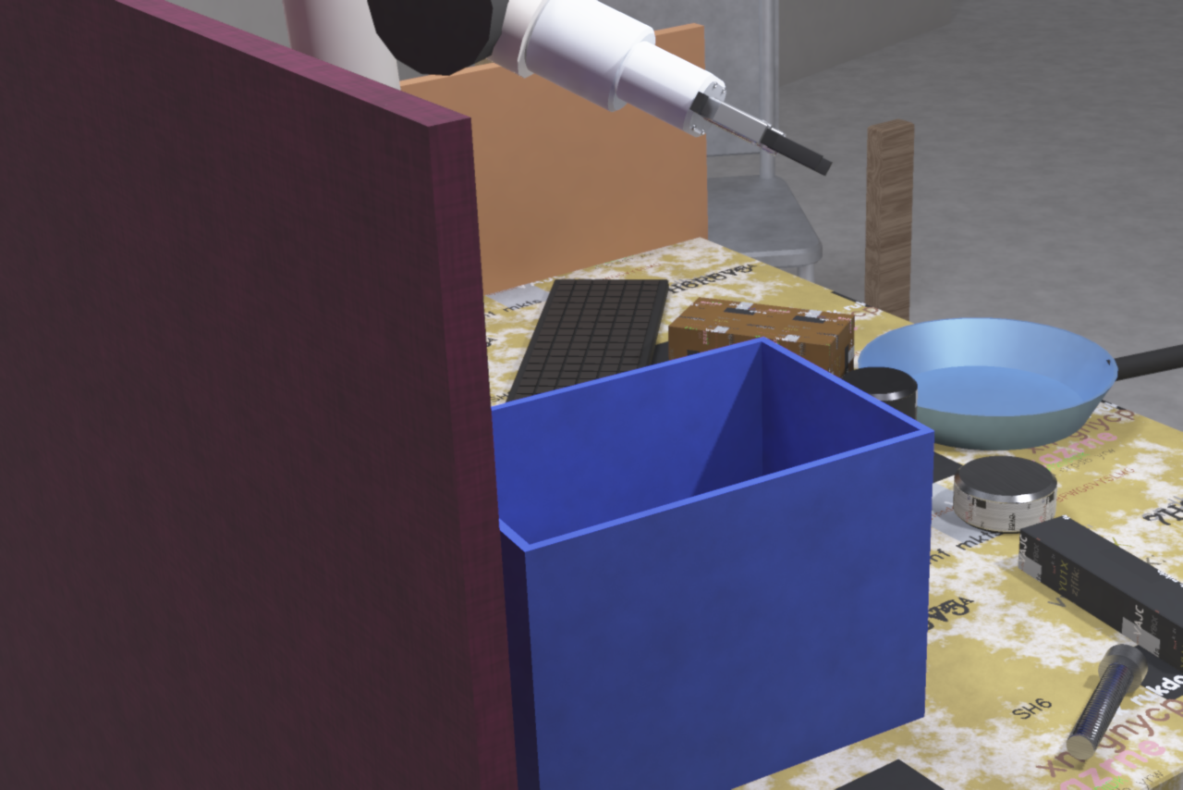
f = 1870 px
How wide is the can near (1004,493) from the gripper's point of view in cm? 8 cm
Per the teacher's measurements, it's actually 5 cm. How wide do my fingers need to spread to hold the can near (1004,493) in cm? 5 cm
